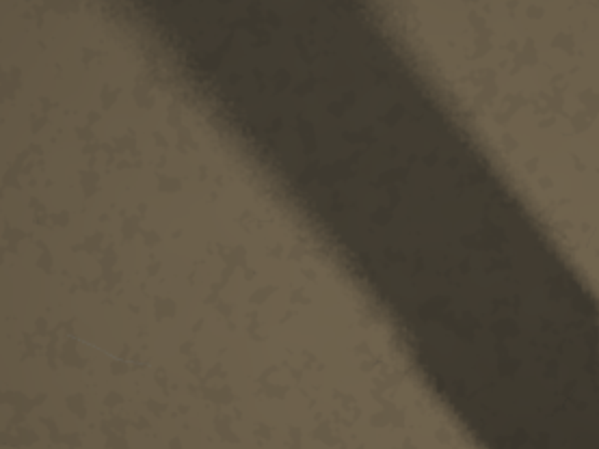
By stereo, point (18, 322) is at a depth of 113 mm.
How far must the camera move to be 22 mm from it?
91 mm
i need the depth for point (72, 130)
110 mm
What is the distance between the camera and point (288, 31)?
105 mm
